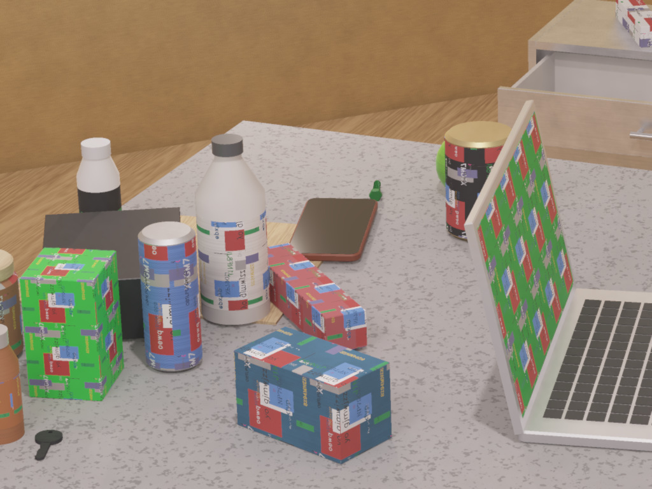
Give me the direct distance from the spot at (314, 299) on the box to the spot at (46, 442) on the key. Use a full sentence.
The 3D distance between the spot at (314, 299) on the box and the spot at (46, 442) on the key comes to 1 foot.
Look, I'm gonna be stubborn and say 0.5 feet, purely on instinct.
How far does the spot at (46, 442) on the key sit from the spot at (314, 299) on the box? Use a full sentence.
A straight line from the spot at (314, 299) on the box to the spot at (46, 442) on the key would be 1 foot long.
